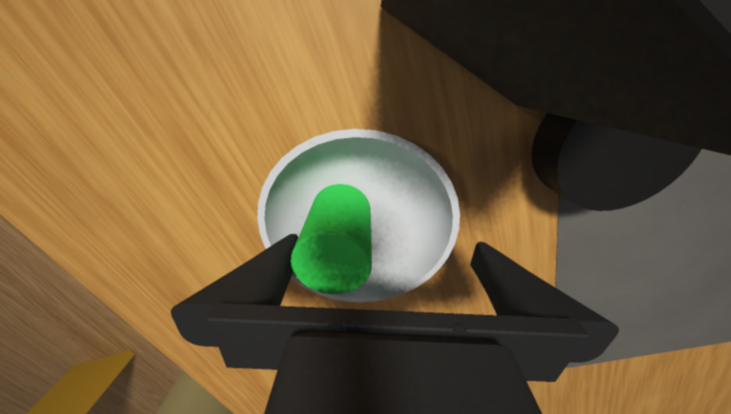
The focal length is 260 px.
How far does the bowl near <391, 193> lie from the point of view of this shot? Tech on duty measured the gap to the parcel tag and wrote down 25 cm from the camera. Looks like 13.6 cm.
